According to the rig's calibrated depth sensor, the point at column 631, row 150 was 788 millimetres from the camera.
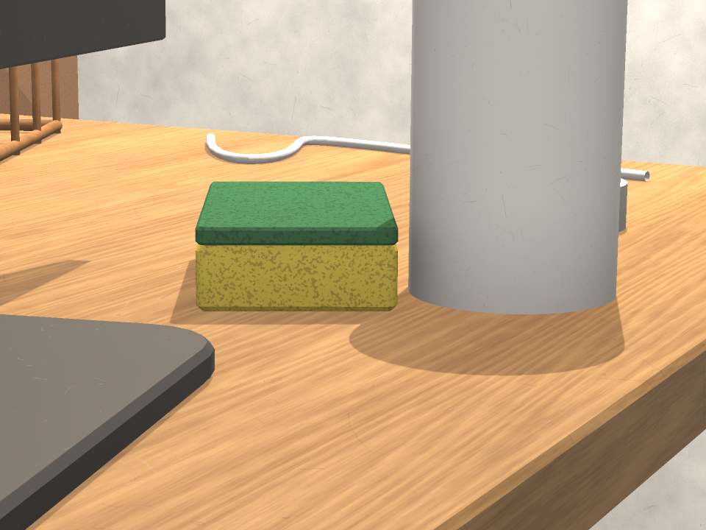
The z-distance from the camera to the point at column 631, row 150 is 788 millimetres.
